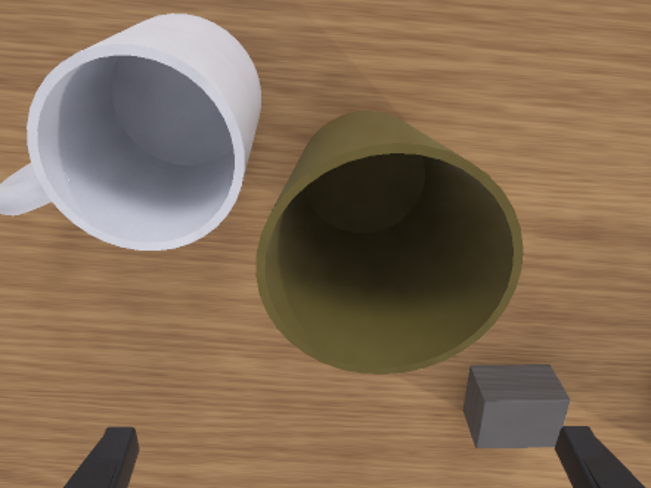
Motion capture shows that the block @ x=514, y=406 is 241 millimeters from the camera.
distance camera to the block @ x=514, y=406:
241 millimeters
